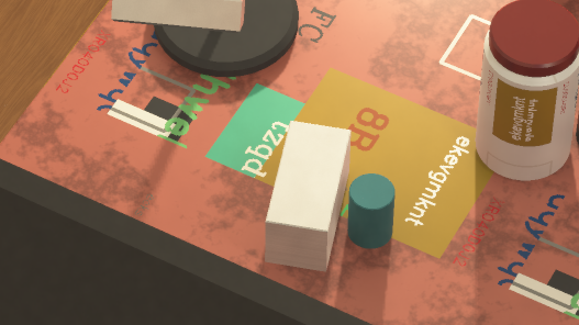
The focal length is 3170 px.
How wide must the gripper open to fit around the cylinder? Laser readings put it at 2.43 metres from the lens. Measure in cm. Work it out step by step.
Depth = 243.0 cm (as stated)
Edge pixels: (349, 209), (393, 212)
Size in pixels = √((393 − 349)² + (212 − 209)²) = 44 px
Real size = depth × size in pixels ÷ focal length = 243.0 × 44 ÷ 3170 = 3.4 cm
